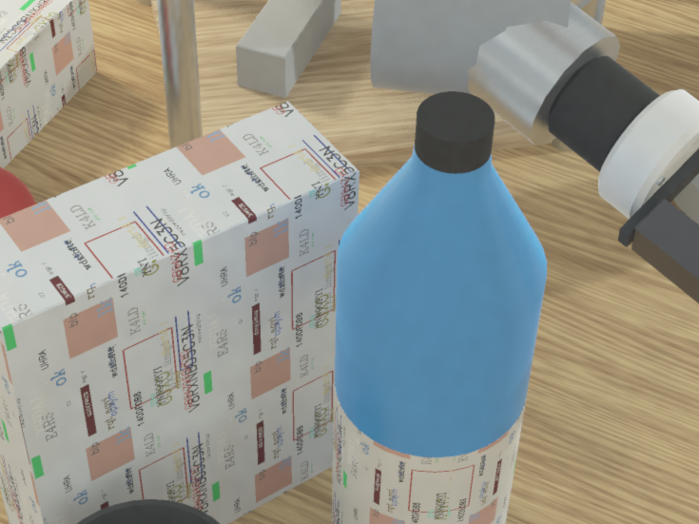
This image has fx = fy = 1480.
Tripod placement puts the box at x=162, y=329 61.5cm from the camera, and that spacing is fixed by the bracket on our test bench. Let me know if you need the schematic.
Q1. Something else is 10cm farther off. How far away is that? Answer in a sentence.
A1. It works out to 71.5cm.

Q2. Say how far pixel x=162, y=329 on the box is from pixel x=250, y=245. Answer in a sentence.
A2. Between pixel x=162, y=329 on the box and pixel x=250, y=245, the distance is 5cm.

